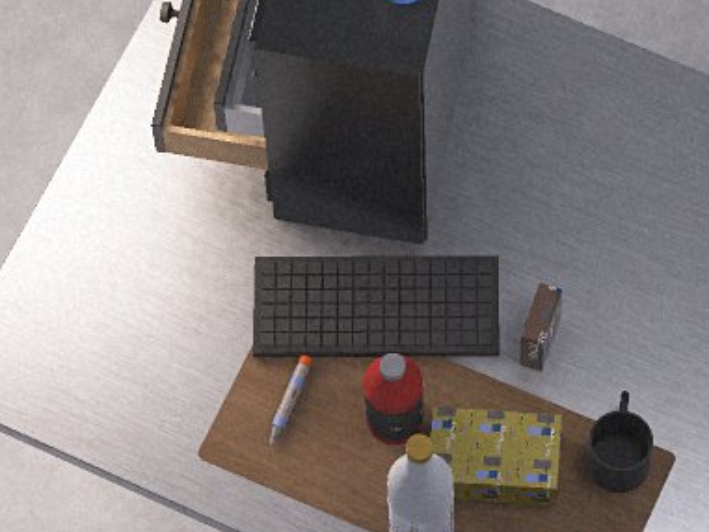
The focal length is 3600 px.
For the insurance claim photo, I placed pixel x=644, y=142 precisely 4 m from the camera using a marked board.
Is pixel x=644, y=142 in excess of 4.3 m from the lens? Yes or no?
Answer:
No
